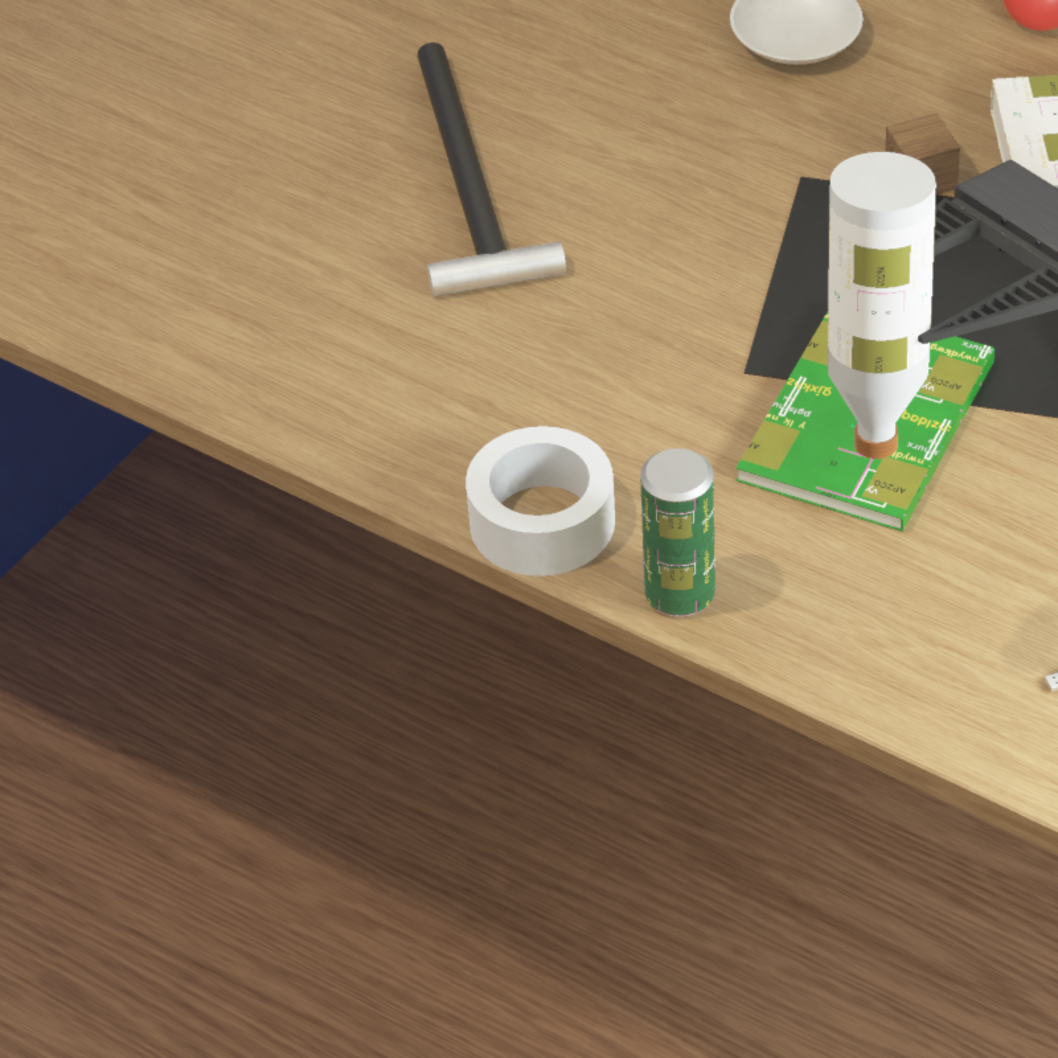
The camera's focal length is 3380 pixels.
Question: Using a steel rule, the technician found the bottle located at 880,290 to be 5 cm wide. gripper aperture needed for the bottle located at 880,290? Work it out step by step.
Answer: Actual size = 5.0 cm, as given
Answer: 5.0 cm
